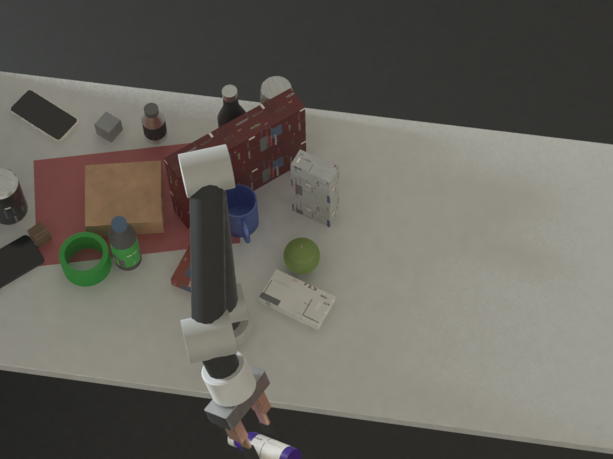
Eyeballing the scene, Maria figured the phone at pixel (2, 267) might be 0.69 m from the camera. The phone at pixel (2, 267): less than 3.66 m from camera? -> Yes.
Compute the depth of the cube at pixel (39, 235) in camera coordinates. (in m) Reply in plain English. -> The distance between the lens and the cube at pixel (39, 235) is 2.8 m.
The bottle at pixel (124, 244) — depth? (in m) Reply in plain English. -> The camera is separated from the bottle at pixel (124, 244) by 2.7 m.
